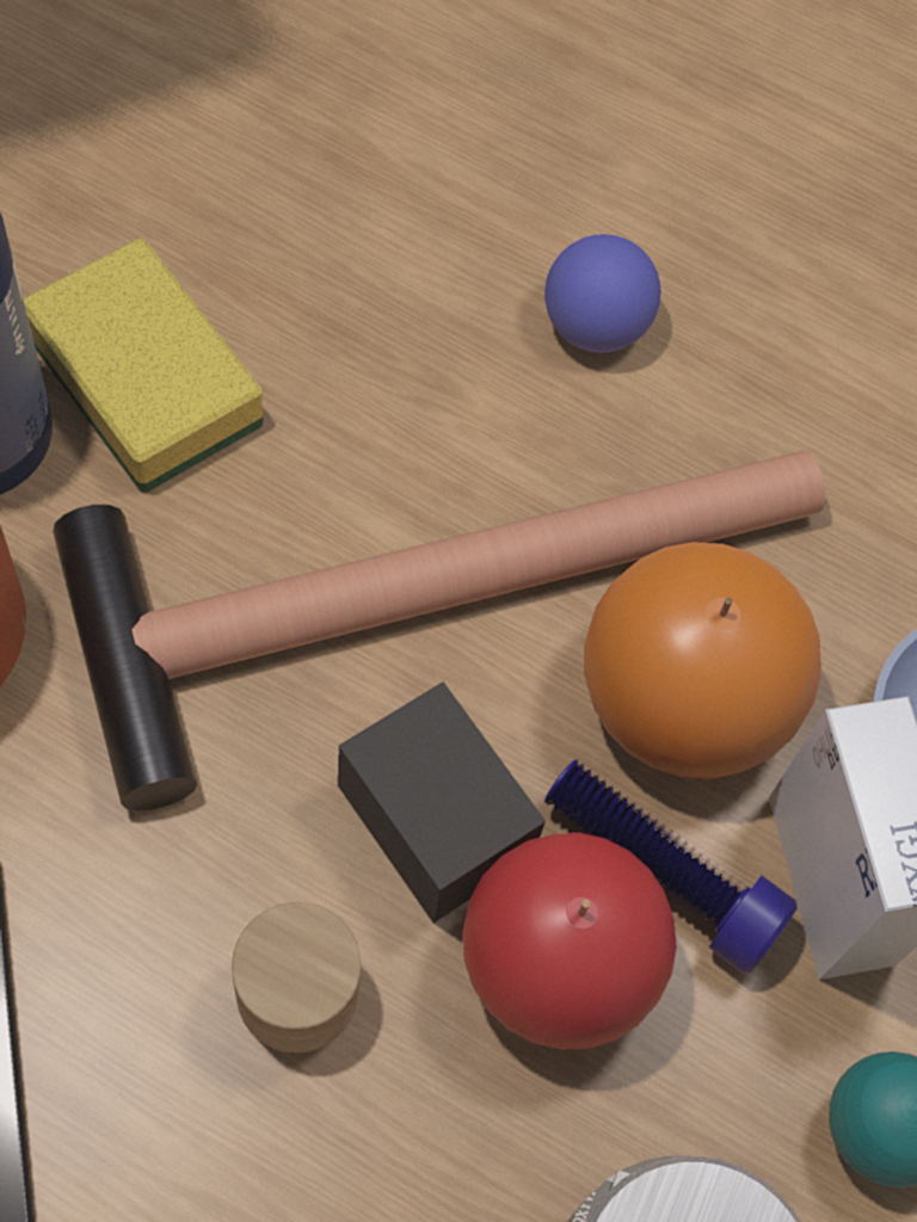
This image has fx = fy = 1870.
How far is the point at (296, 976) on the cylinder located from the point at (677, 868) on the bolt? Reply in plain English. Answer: Close to 5.4in.
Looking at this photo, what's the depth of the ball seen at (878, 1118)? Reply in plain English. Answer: The ball seen at (878, 1118) sits about 23.2in away.
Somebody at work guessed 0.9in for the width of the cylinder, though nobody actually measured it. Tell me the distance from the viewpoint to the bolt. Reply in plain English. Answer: Its depth is about 25.1in.
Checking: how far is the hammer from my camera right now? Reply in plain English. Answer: 26.4in from the camera.
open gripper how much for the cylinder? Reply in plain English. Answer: The cylinder: about 1.6in.
